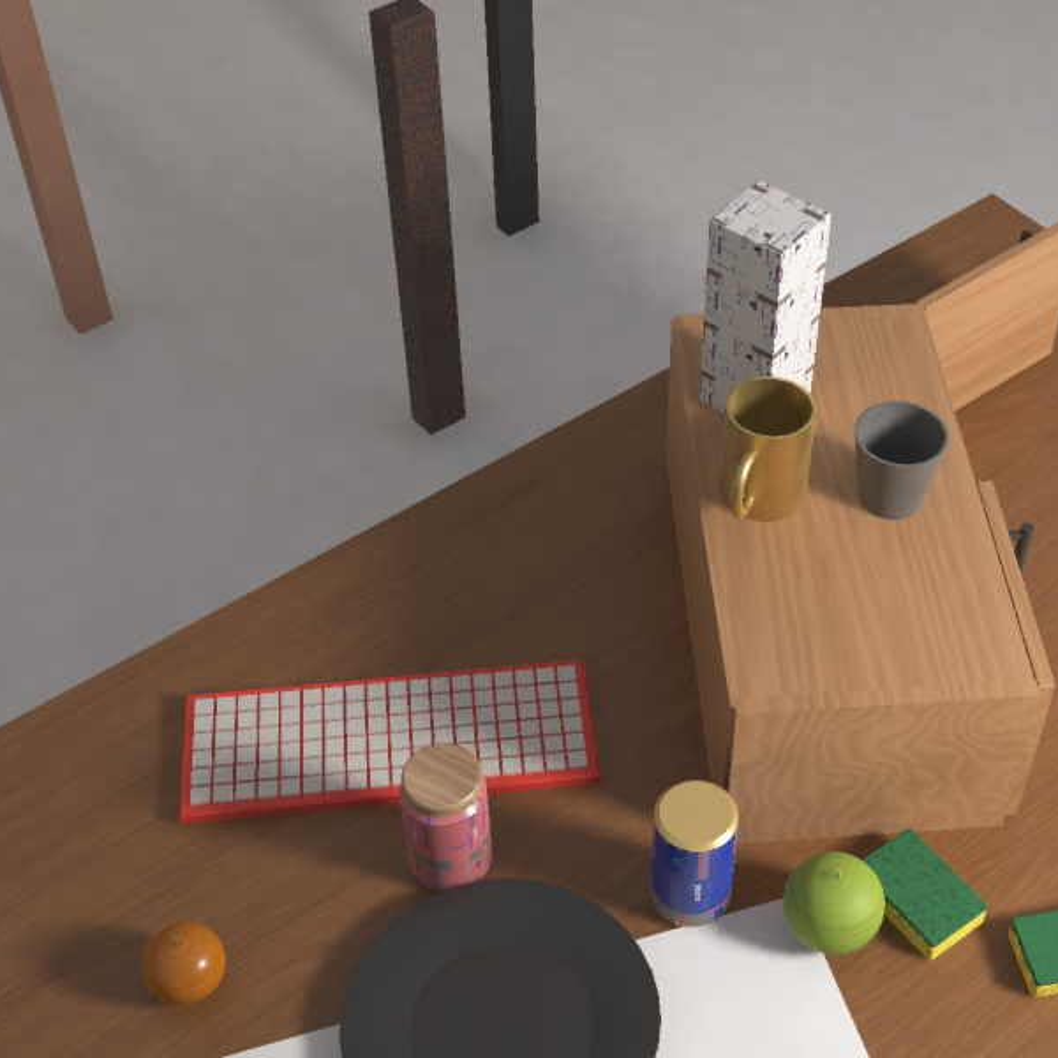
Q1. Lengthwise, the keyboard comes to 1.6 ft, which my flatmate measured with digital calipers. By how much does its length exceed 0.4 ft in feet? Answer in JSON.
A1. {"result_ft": 1.2}

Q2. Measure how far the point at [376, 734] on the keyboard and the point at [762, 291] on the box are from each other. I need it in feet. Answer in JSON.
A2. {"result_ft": 2.3}

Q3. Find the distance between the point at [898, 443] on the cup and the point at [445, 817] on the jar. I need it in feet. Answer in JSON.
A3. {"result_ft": 2.2}

